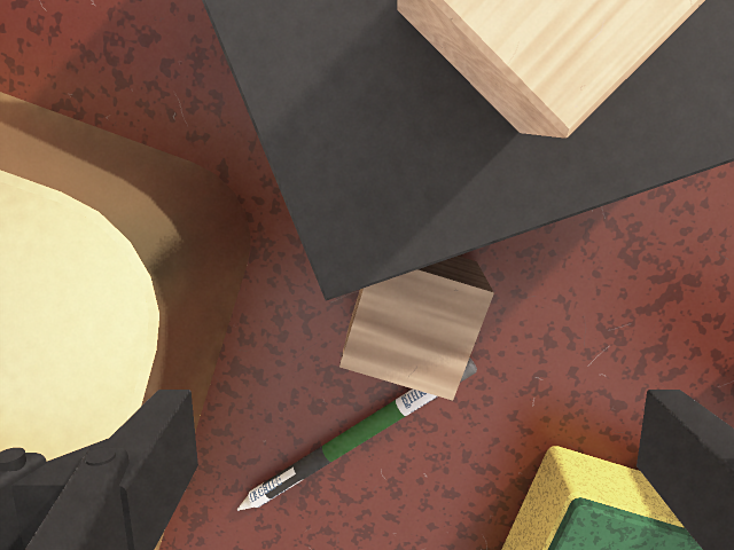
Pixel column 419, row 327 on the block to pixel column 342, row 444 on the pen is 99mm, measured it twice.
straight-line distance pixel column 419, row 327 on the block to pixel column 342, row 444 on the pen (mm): 99
